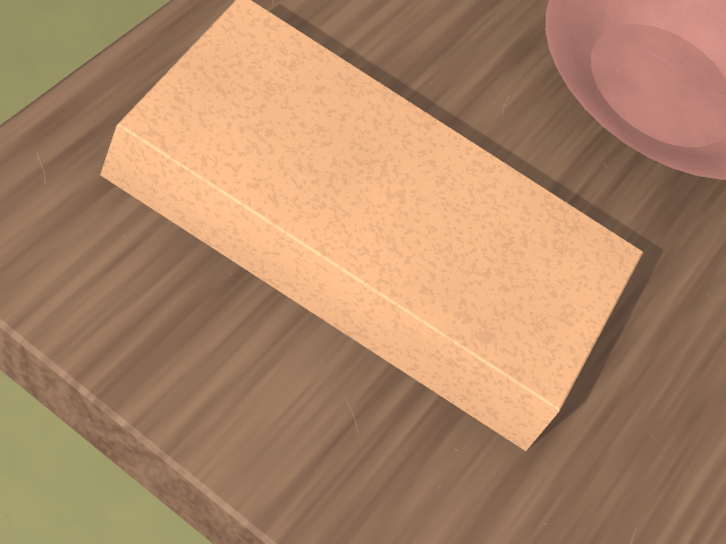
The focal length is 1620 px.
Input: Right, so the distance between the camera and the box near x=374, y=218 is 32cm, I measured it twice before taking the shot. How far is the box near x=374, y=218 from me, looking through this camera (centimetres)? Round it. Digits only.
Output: 32
